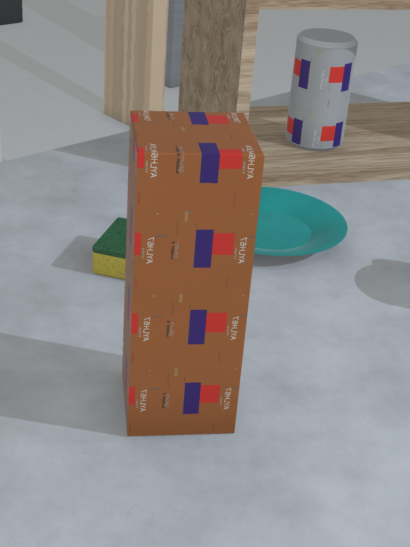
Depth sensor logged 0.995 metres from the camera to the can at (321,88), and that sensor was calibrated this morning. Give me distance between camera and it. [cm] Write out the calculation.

Depth = 99.5 cm (your figure)
No estimate is needed, so the answer is 99.5 cm.
